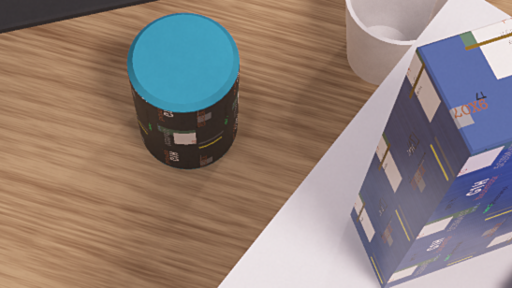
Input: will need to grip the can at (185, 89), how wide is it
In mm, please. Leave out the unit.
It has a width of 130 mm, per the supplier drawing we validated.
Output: 130
